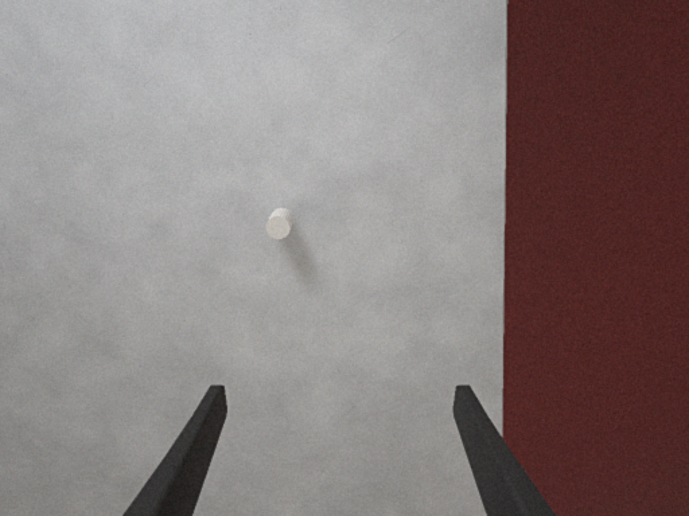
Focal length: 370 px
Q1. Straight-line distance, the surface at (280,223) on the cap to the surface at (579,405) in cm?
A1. I get 131.9 cm.

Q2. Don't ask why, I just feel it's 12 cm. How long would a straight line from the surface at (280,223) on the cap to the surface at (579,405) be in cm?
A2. That's roughly 131.9 cm.

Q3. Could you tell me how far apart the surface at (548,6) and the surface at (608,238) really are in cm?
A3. It comes to 58.9 cm.

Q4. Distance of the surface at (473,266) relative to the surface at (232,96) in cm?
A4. My estimate is 25 cm.

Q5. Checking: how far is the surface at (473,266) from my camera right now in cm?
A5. I'd say 34.5 cm.

